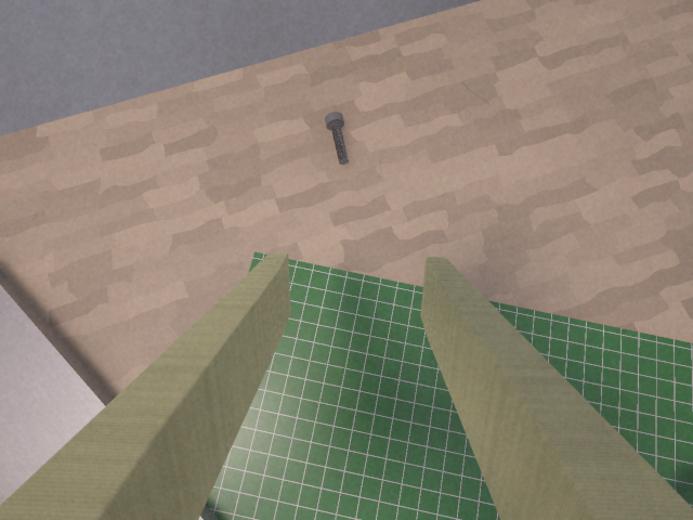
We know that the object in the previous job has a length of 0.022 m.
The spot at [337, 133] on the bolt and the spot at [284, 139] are 0.034 m apart.
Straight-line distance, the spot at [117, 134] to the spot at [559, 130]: 0.278 m.
